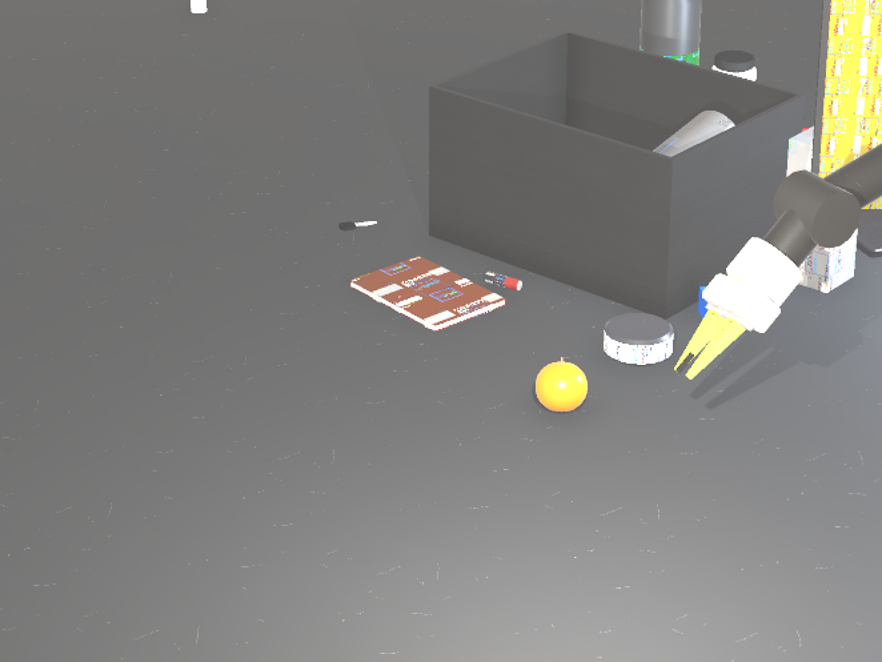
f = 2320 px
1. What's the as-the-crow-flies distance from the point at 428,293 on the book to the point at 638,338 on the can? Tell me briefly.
approx 32 cm
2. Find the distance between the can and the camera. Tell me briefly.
Approximately 283 cm.
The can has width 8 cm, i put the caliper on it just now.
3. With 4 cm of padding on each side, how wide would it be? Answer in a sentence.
That comes to 16 cm.
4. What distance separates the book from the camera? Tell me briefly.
Depth: 291 cm.
